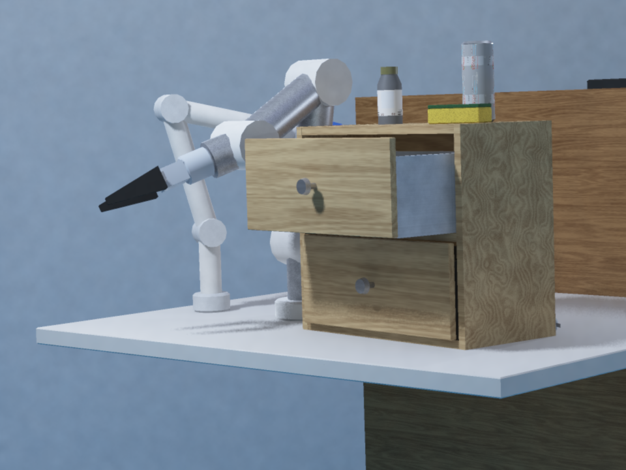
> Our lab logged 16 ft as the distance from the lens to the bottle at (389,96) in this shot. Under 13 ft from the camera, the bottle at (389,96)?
no
